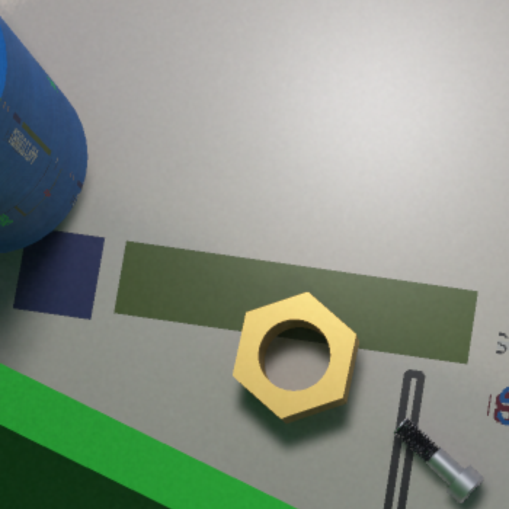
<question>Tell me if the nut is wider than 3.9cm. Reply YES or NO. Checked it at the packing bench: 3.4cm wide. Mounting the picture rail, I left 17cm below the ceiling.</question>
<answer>NO.</answer>
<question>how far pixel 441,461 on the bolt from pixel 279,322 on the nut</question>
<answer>5.4cm.</answer>
